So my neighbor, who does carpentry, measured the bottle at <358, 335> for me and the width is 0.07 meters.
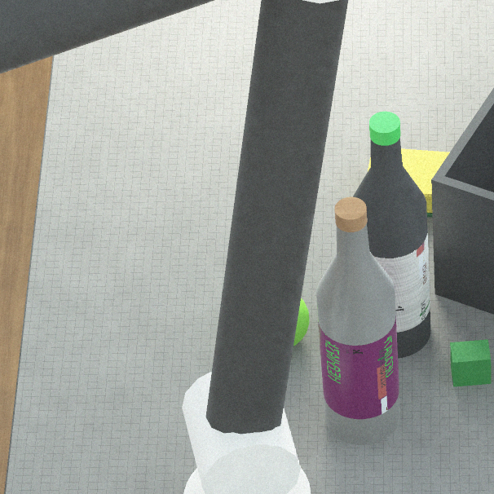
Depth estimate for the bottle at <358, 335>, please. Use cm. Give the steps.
Physical size = 7.0 cm (as stated)
Edges: (318, 323), (395, 319)
Apparent size = √((395 - 318)² + (323 - 319)²) = 77 px
Focal length ≈ 3110 px
Depth = focal length · physical size / apparent size = 3110 · 7.0 / 77 = 282.7 cm
